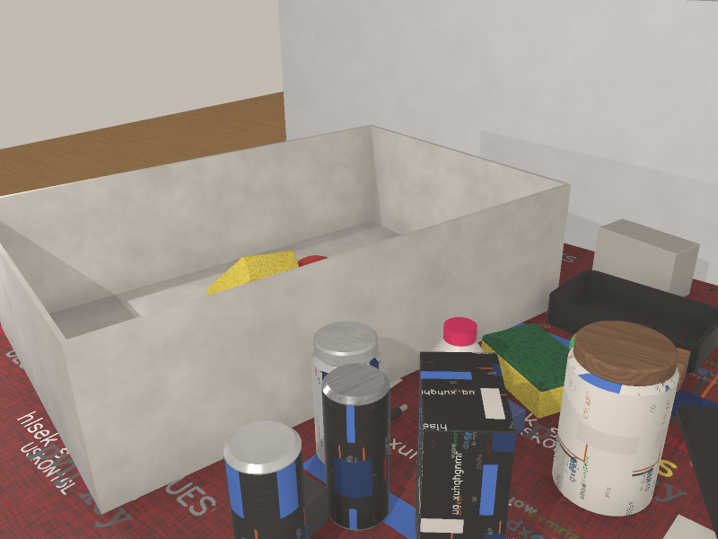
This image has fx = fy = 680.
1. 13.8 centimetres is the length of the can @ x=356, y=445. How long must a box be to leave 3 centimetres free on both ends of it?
It works out to 19.8 centimetres.
